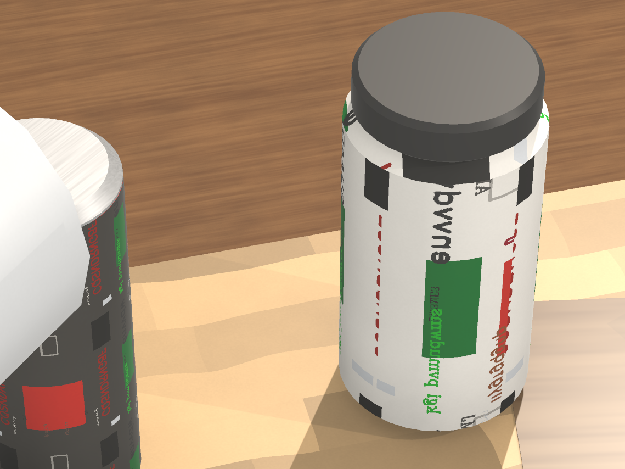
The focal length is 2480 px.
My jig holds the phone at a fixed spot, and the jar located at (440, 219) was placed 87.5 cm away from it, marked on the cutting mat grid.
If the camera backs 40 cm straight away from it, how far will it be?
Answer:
127.5 cm
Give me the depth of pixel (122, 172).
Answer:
about 84.4 cm
